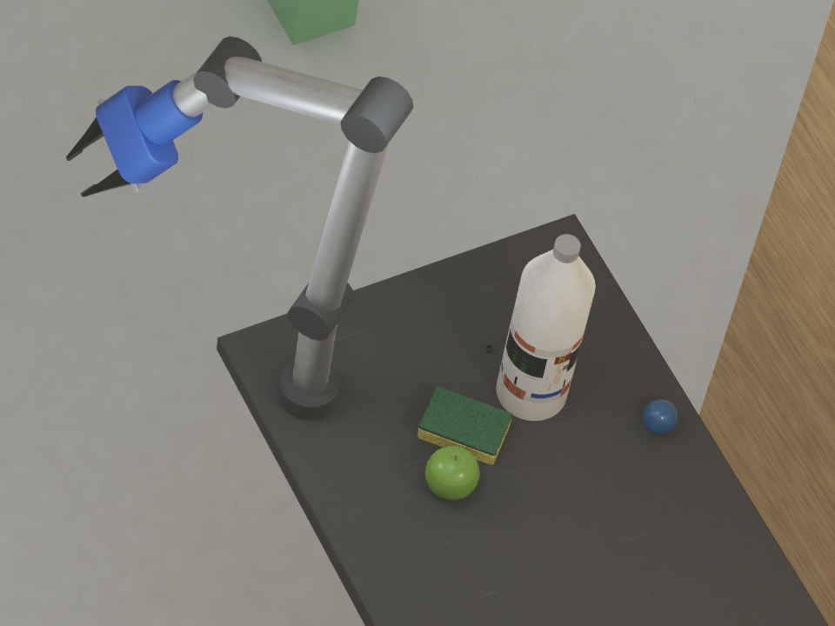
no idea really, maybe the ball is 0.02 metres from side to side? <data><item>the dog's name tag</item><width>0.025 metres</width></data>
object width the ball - 0.04 metres
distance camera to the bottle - 3.98 metres
